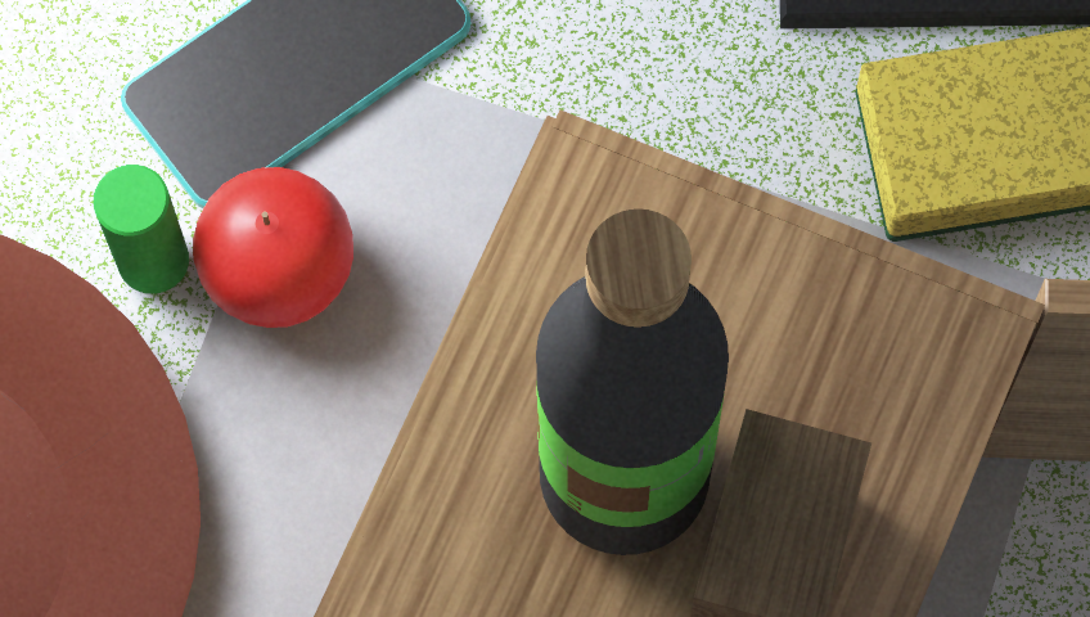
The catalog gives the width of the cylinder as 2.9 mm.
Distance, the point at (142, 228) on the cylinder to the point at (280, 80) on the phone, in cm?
Estimated: 12.3 cm.
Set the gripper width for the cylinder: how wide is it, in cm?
2.9 mm can't be right. It looks like about 2.9 cm.
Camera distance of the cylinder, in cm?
130.3 cm from the camera.
